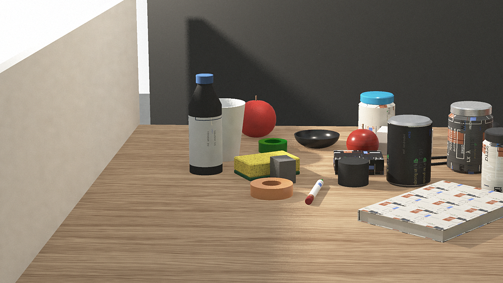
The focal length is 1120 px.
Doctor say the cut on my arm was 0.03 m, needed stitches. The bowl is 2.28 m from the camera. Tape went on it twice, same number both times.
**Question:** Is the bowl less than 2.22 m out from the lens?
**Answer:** No.

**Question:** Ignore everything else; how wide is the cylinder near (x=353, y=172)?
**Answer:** 0.05 m.

